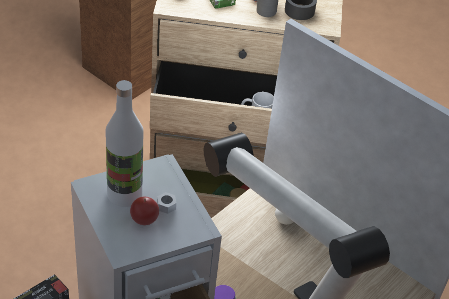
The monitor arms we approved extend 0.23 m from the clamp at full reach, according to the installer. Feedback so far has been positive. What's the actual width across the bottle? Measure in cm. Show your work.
Distance from the camera ≈ 182.2 cm
Endpoints: (106, 143), (143, 143)
Size in the image = 143 − 106 = 37 px
Focal length ≈ 910 px
True size = distance from the camera × size in the image ÷ focal length = 182.2 × 37 ÷ 910 = 7.4 cm
